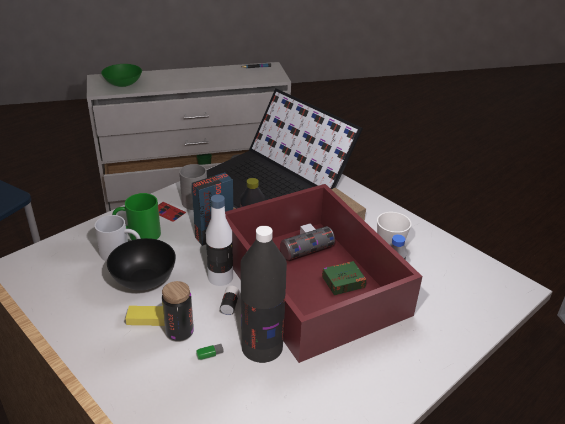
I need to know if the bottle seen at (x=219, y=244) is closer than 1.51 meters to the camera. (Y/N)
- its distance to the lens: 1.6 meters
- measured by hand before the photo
N

